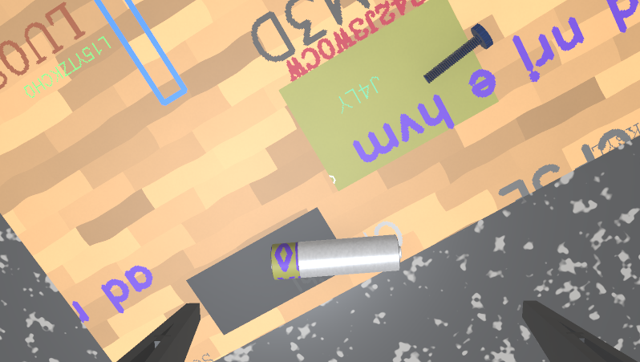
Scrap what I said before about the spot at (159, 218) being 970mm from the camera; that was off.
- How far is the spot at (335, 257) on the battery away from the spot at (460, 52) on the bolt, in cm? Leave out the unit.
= 9
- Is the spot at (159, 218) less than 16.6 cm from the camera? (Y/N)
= N
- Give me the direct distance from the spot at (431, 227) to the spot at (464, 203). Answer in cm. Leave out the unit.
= 1.7
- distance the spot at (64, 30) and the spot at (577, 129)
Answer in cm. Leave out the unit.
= 19.9
